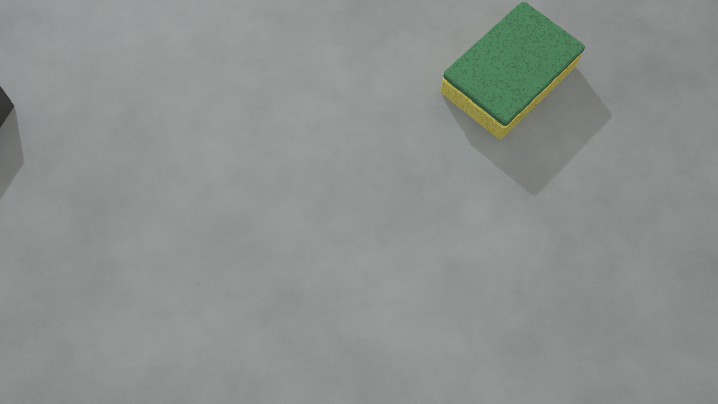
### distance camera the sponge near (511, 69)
Somewhere near 21.3 in.

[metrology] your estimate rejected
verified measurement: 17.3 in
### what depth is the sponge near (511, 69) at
17.3 in.

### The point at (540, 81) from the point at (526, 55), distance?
Straight line: 0.7 in.

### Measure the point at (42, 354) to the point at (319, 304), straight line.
I get 5.5 in.

